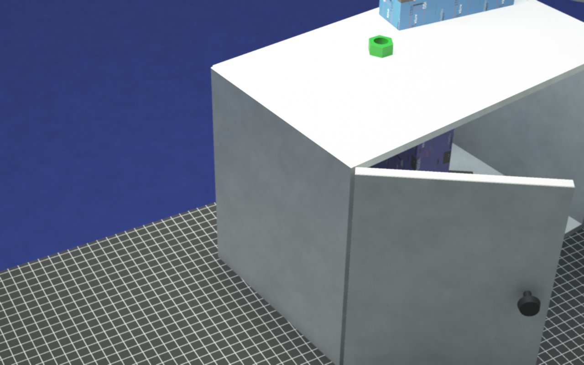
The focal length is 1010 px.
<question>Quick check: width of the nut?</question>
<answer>Probably around 0.03 metres.</answer>
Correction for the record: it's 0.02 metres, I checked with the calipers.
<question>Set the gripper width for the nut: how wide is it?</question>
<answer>0.02 metres, going by the figure you gave.</answer>
